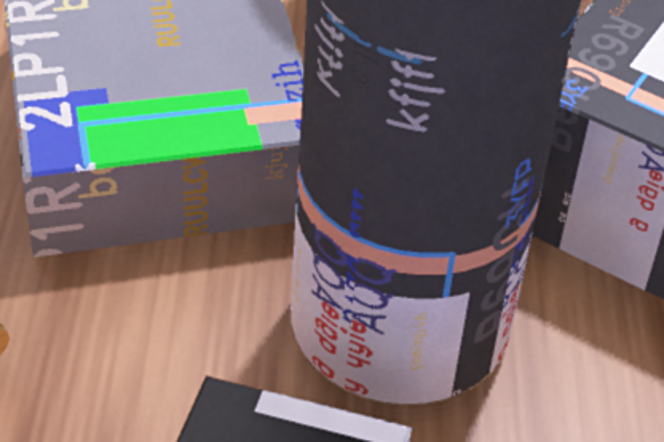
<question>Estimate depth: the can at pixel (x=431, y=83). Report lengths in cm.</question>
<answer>26 cm</answer>
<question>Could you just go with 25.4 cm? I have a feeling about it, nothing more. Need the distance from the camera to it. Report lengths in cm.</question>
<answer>26 cm</answer>
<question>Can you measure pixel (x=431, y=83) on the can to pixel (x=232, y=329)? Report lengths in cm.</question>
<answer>11 cm</answer>
